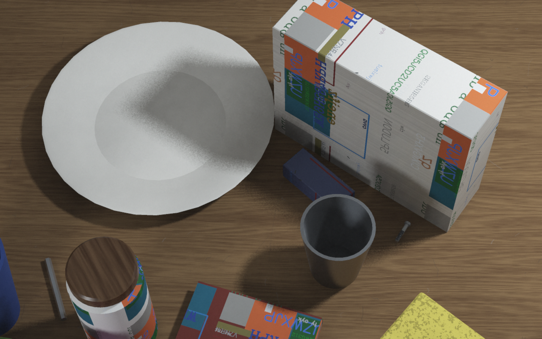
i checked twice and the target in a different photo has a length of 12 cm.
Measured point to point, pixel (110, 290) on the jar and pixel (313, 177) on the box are 26.4 cm apart.
